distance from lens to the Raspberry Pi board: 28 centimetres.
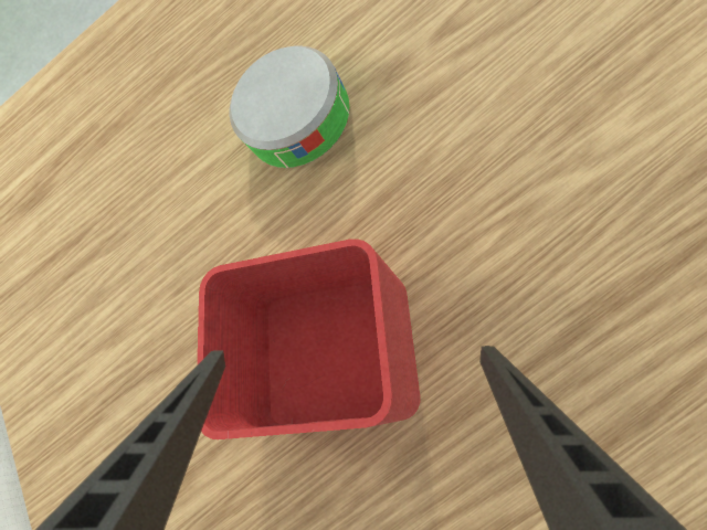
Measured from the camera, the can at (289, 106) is 30 centimetres away.
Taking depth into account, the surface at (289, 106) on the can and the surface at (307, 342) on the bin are 16 centimetres apart.
